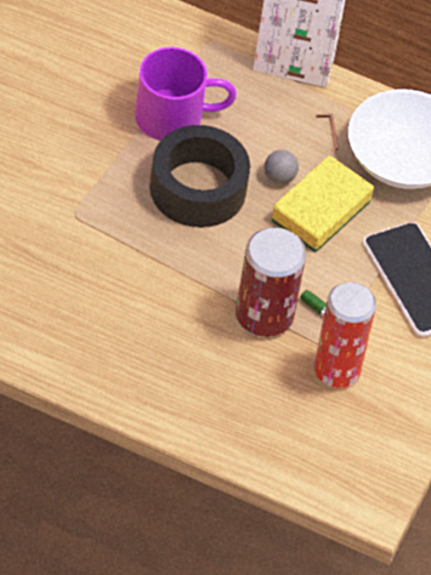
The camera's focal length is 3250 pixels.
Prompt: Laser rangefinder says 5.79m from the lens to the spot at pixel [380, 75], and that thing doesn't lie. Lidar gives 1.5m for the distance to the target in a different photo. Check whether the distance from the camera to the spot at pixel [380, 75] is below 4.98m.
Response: no

